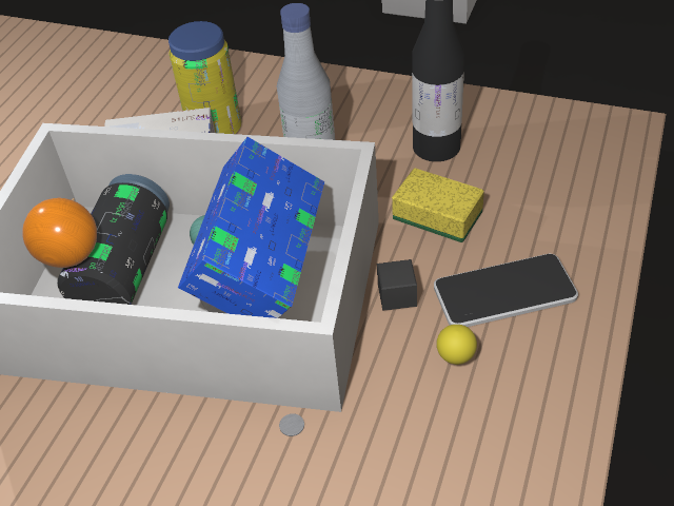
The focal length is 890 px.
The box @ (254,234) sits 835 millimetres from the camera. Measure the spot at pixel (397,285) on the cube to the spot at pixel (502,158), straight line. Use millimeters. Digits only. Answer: 270
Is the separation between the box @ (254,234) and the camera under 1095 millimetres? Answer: yes
